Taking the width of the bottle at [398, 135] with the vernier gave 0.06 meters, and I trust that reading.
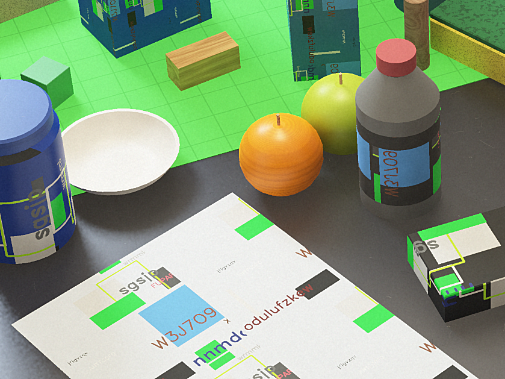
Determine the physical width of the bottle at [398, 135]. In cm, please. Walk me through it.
Physical span ≈ 6.0 cm (given)
No estimate is needed, so the answer is 6.0 cm.
